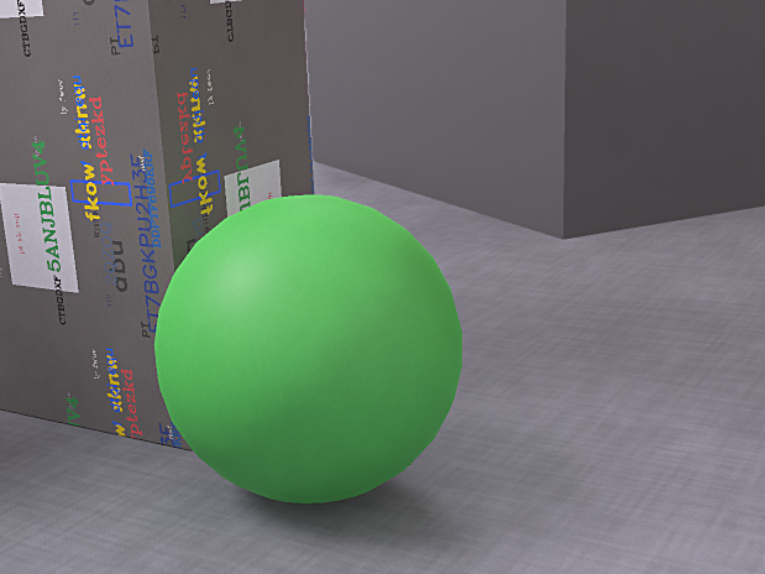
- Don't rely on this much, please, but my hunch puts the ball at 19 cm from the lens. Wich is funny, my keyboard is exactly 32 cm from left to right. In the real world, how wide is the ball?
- 6.4 cm.
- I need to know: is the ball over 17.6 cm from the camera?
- Yes.
